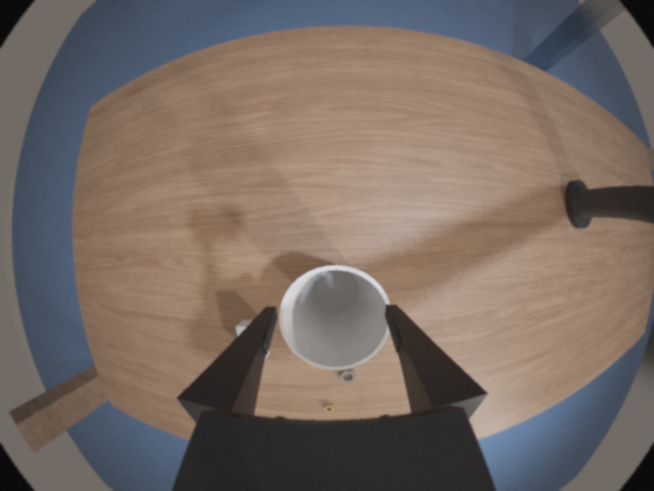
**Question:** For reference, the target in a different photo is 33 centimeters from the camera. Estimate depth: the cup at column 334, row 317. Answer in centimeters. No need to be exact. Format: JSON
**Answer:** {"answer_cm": 27}

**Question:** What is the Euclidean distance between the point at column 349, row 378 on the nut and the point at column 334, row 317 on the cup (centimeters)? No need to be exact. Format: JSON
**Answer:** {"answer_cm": 10}

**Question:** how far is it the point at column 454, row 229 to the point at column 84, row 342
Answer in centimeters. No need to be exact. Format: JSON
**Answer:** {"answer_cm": 229}

